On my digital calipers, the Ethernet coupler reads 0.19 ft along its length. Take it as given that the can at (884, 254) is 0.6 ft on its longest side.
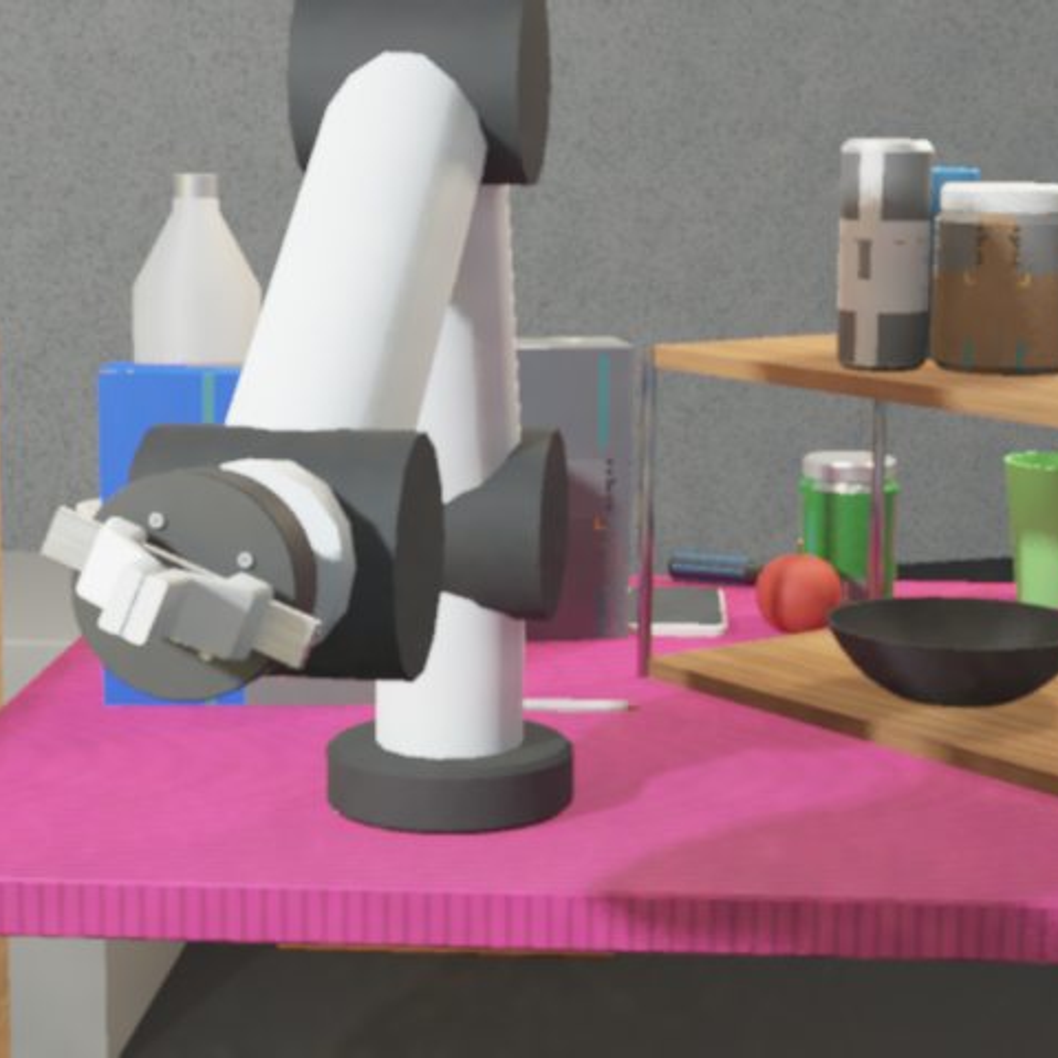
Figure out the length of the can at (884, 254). 0.6 ft.
